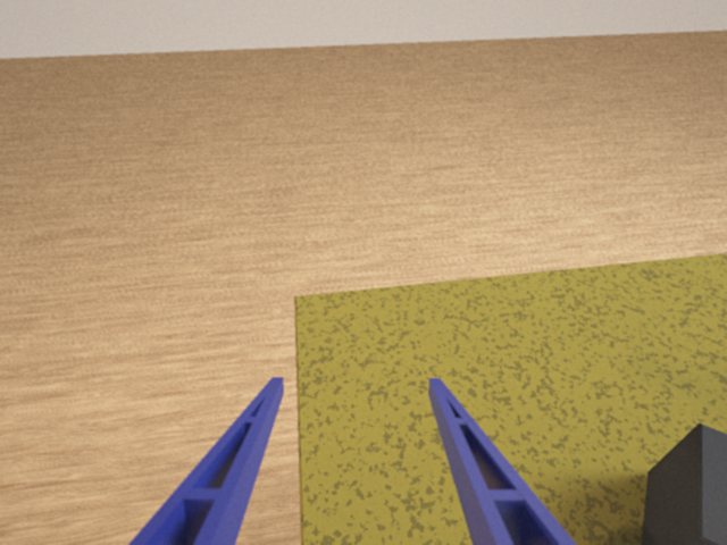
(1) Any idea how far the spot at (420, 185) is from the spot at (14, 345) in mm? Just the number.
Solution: 1744
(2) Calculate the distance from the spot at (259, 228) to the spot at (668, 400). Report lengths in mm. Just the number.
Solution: 1712
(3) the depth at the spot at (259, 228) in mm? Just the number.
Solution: 1843
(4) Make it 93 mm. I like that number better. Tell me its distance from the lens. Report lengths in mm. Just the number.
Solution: 1843
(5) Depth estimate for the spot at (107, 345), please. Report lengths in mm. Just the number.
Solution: 1364
